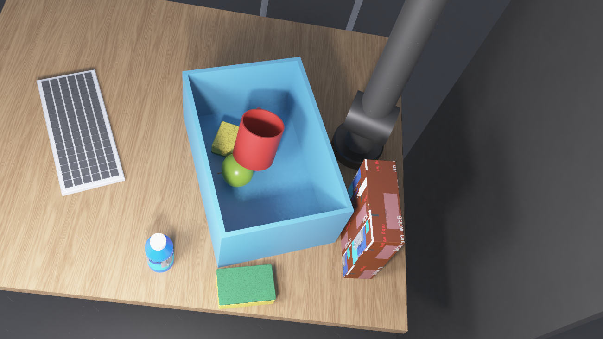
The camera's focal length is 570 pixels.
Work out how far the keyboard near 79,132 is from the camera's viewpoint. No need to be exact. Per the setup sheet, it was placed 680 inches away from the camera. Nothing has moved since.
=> That 680 inches doesn't fit this picture. I'd estimate 49 inches.
